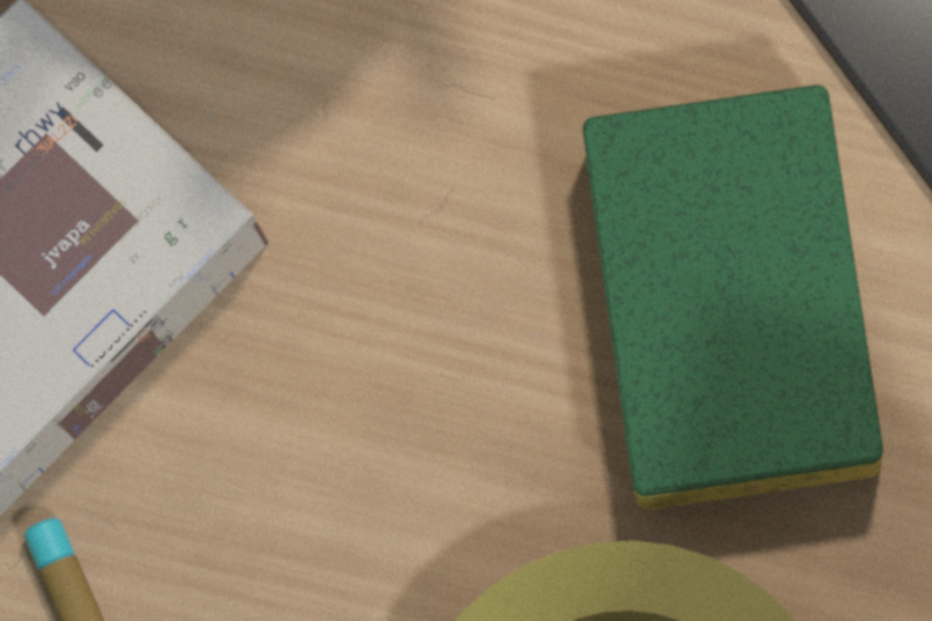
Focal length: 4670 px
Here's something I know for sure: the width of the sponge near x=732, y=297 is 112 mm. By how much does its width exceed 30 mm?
82 mm

